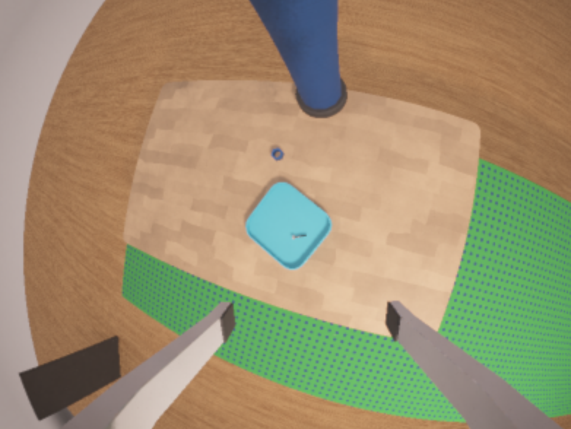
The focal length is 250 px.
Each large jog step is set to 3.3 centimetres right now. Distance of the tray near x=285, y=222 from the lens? 41.3 centimetres
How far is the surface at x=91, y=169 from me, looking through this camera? 184.9 centimetres
